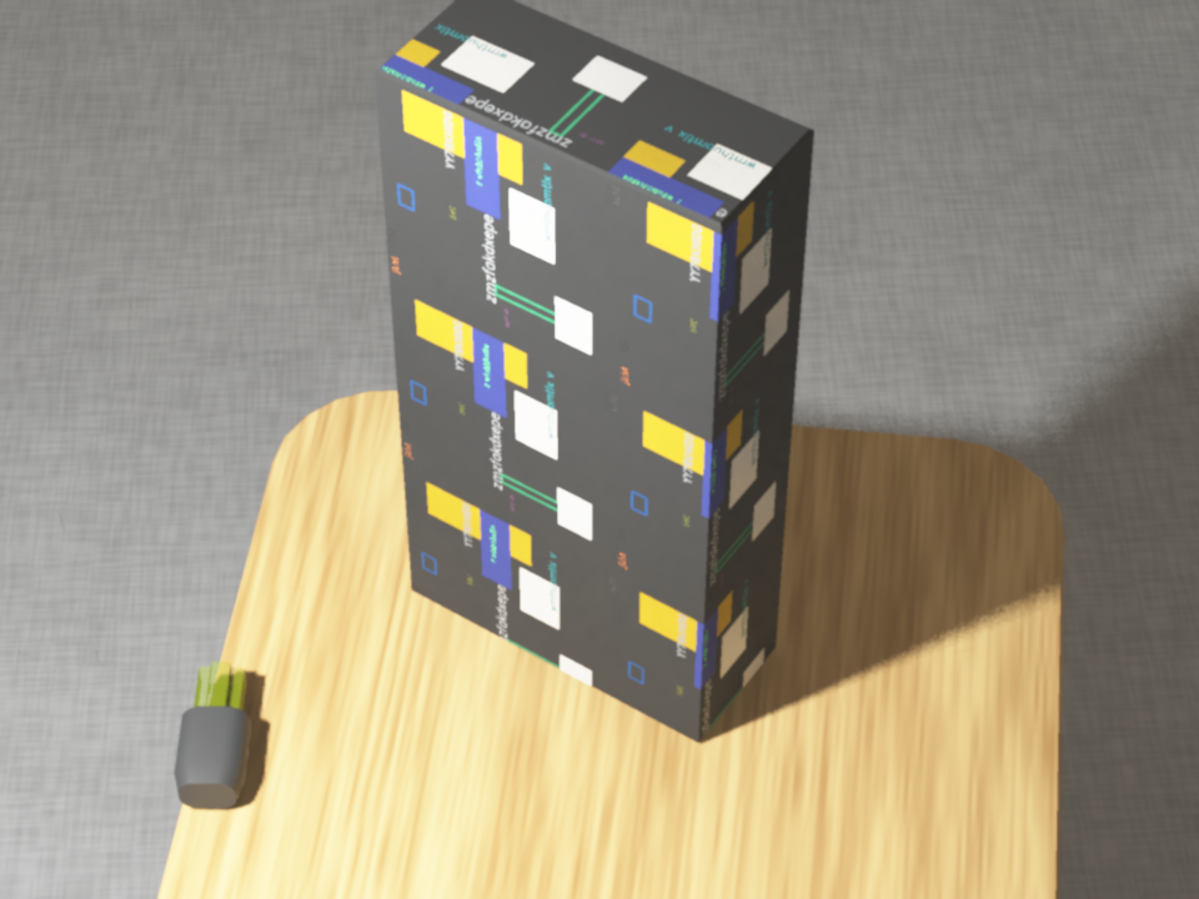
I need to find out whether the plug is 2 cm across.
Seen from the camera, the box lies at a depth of 66.6 cm.
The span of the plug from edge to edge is 1.7 cm.
